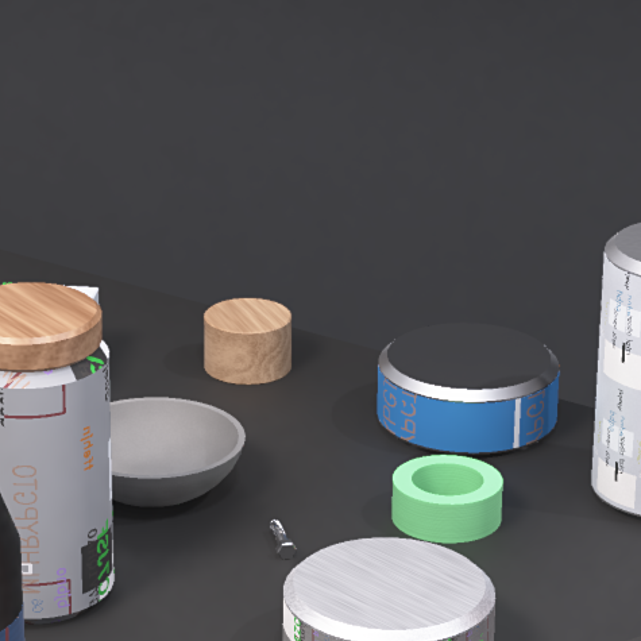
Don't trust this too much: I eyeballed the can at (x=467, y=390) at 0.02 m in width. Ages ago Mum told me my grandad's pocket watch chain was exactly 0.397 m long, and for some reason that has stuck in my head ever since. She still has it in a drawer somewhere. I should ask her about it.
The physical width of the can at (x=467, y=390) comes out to 0.083 m.
